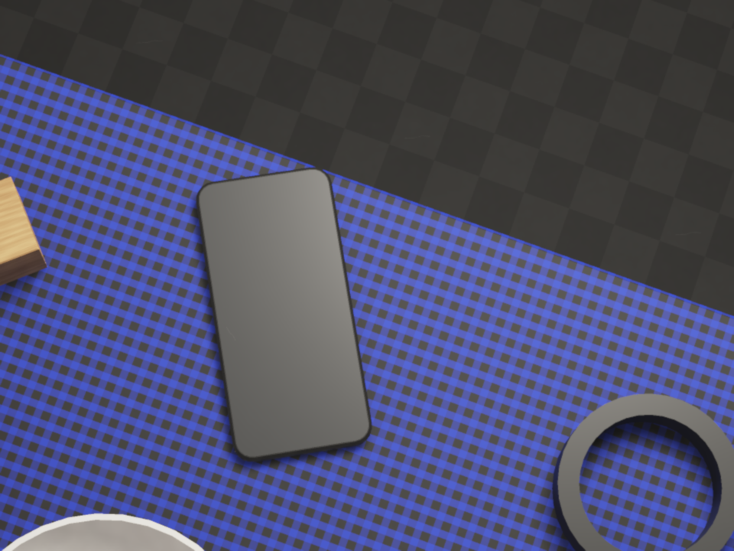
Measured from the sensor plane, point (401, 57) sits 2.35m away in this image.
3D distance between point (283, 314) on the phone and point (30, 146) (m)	0.186
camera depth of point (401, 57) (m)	2.35
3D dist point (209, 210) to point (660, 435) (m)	0.299
